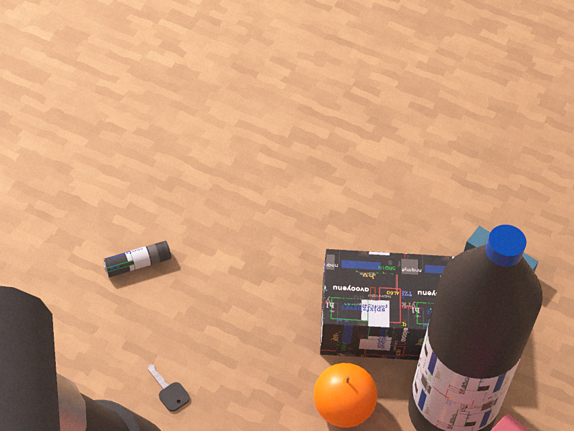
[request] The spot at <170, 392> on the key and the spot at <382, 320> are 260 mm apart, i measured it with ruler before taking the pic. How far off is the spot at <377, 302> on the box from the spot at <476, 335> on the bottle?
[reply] 249 mm.
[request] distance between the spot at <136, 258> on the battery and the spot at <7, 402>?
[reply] 719 mm.
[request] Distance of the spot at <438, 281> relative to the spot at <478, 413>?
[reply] 181 mm.
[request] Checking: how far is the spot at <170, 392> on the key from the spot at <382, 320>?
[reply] 260 mm.
